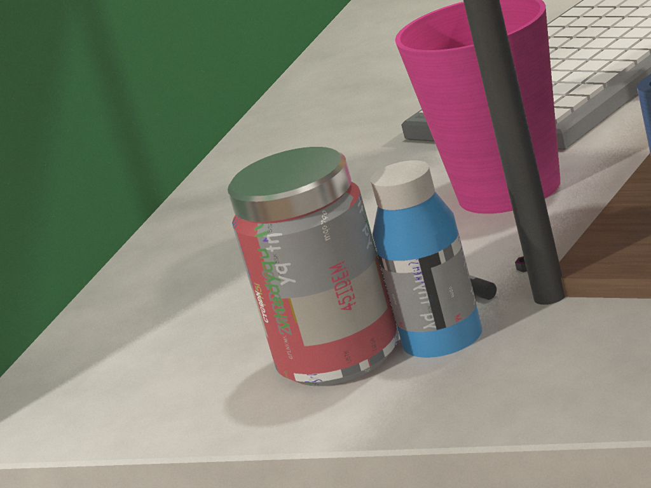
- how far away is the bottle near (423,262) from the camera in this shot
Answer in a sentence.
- Relative to the camera, the bottle near (423,262) sits at a depth of 91.1 centimeters.
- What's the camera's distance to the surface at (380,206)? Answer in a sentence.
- The scene depth at the surface at (380,206) is 91.4 centimeters.
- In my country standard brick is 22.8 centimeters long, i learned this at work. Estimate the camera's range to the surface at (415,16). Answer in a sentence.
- The range from the camera to the surface at (415,16) is 147.3 centimeters.
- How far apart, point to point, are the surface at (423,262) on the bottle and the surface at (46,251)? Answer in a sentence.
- The 3D distance between the surface at (423,262) on the bottle and the surface at (46,251) comes to 28.6 centimeters.
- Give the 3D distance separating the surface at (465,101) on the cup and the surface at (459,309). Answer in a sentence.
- The direct distance between the surface at (465,101) on the cup and the surface at (459,309) works out to 16.1 centimeters.
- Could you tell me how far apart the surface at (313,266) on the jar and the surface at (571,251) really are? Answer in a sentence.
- In the real scene, the surface at (313,266) on the jar and the surface at (571,251) are separated by 15.7 centimeters, point to point.
